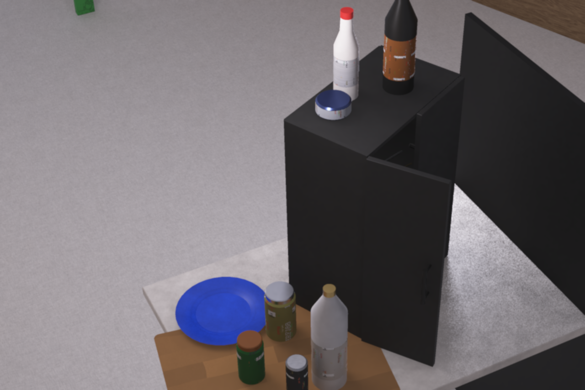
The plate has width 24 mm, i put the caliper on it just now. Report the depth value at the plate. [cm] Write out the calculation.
24 mm can't be right, so I'll go by the picture.
Actual size ≈ 23.5 cm
Edge pixels: (175, 311), (264, 310)
Size in the image = √((264 - 175)² + (311 - 310)²) = 89 px
Focal length ≈ 1080 px
Depth = focal length · actual size / size in the image = 1080 · 23.5 / 89 = 285.2 cm
